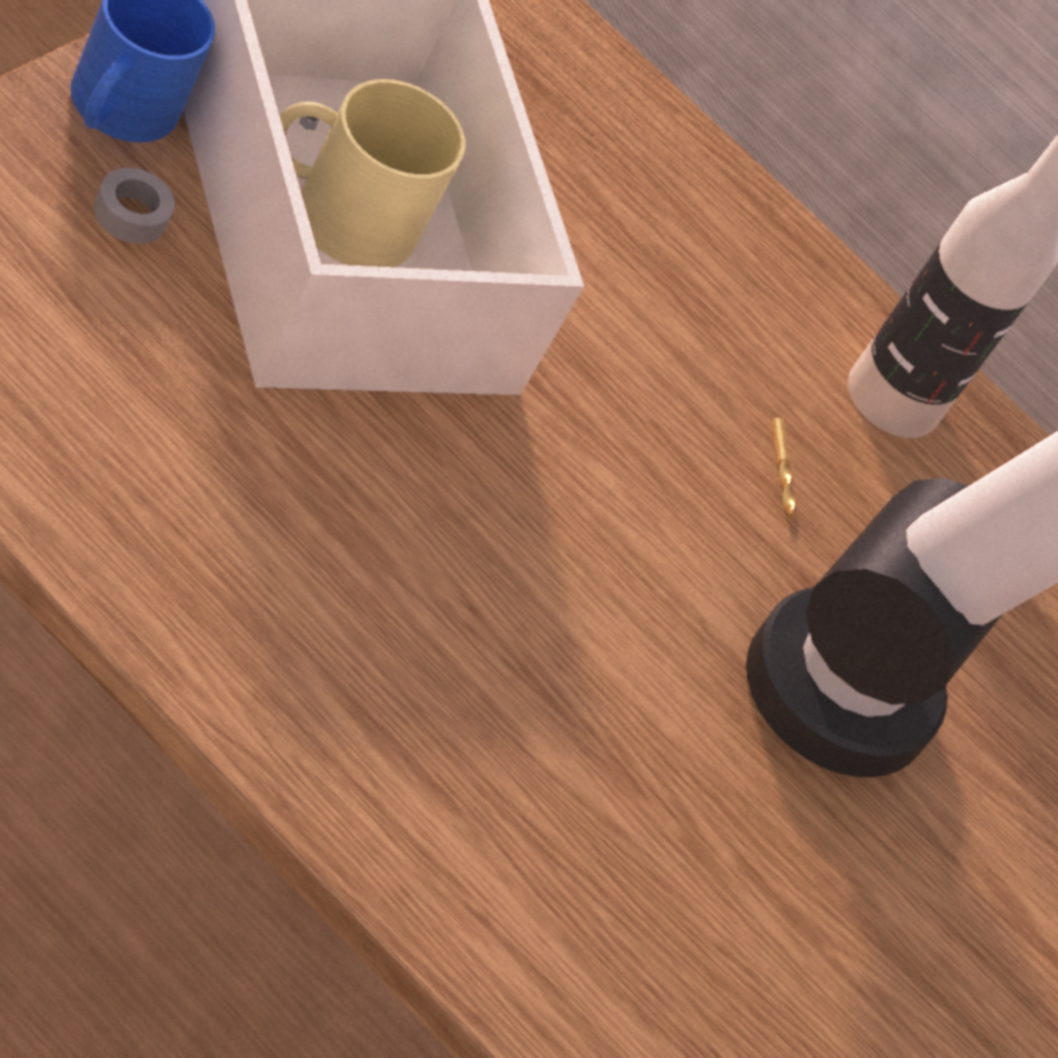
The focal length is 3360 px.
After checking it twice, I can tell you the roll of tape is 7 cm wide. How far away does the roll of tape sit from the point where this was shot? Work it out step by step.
Actual size ≈ 7.0 cm (as stated)
Edges: (98, 190), (169, 220)
Size in the image = √((169 - 98)² + (220 - 190)²) = 77 px
Distance = focal length · actual size / size in the image = 3360 · 7.0 / 77 = 305.5 cm
